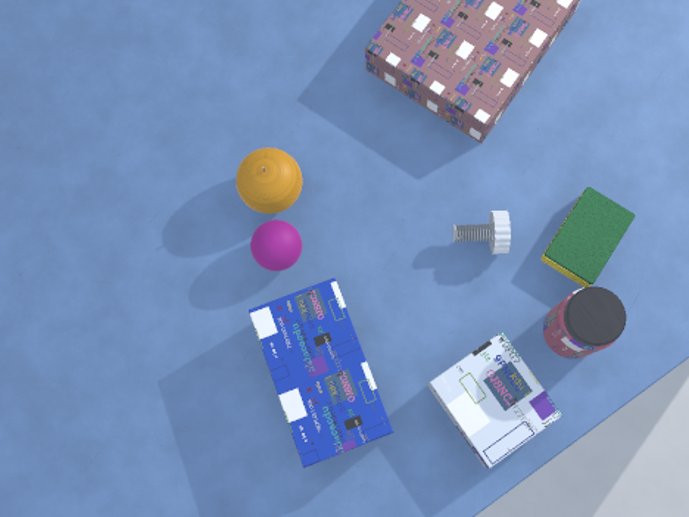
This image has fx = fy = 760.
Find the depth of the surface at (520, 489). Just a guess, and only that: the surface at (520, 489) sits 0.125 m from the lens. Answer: 1.391 m
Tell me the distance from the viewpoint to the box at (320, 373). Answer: 0.768 m
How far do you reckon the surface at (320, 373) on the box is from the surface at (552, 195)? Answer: 0.34 m
